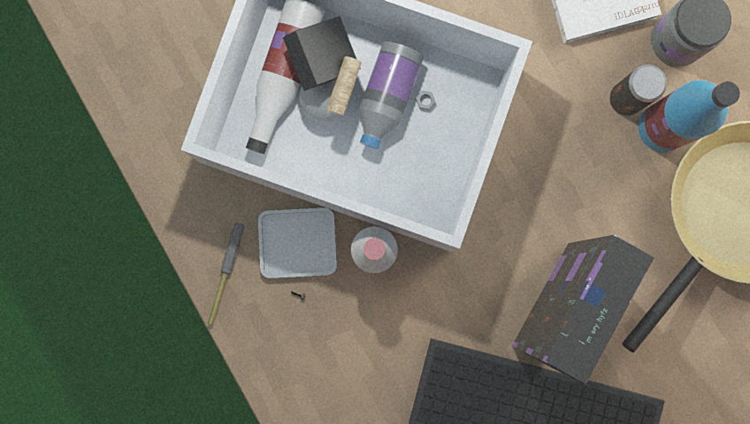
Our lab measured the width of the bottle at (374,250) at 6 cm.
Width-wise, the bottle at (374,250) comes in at 6 cm.
